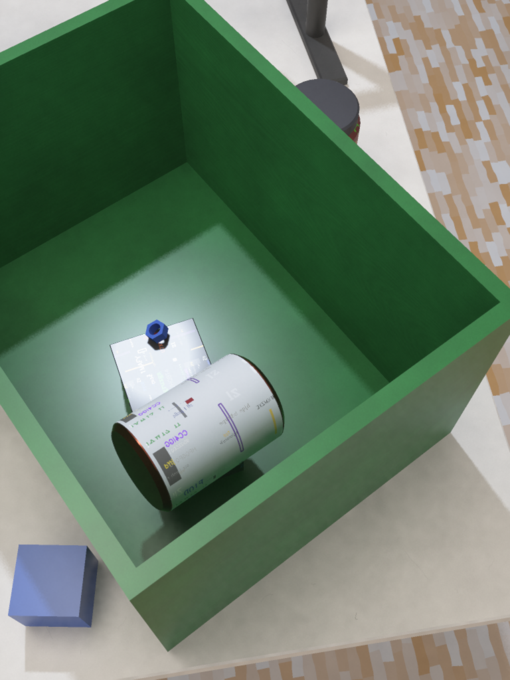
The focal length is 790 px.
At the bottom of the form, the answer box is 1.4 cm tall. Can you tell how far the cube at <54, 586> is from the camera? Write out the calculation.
Physical span ≈ 6.6 cm
Edge pixels: (13, 583), (95, 587)
Span in the image = √((95 - 13)² + (587 - 583)²) = 82 px
Distance from the camera = focal length · physical span / span in the image = 790 · 6.6 / 82 = 63.6 cm
